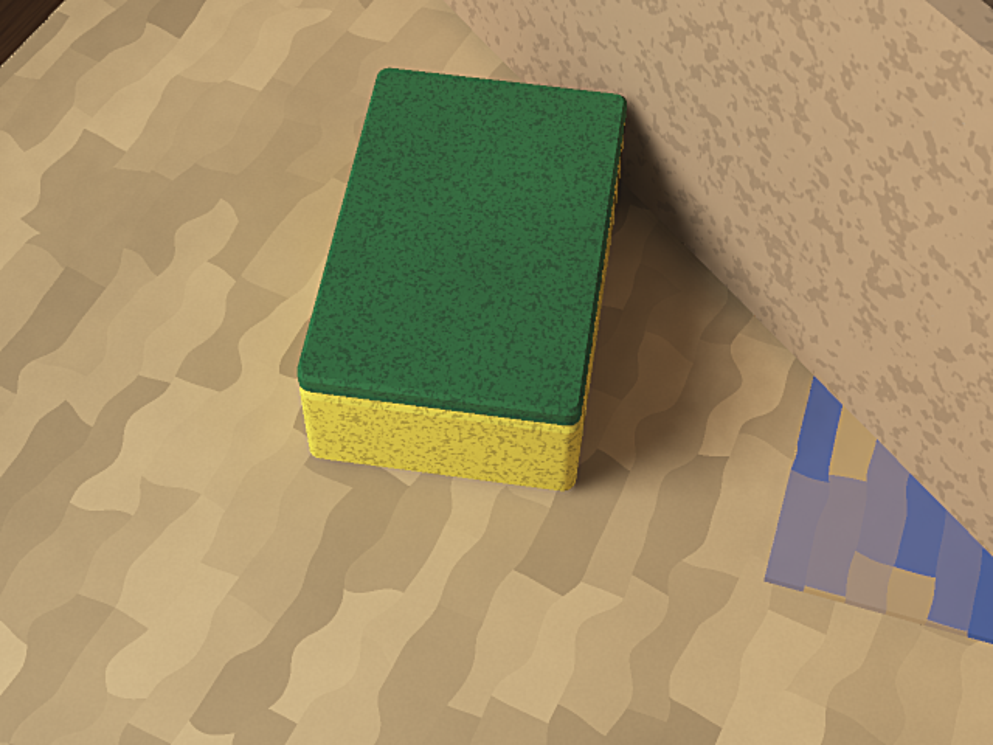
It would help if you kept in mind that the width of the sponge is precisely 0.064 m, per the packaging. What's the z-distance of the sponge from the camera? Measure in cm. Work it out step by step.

True size: about 6.4 cm (as stated)
Edge pixels: (327, 255), (602, 295)
Size in pixels = sqrt((602 - 327)^2 + (295 - 255)^2) = 278 px
Focal length: about 1630 px
Distance from the camera = focal length * true size / size in pixels = 1630 * 6.4 / 278 = 37.5 cm
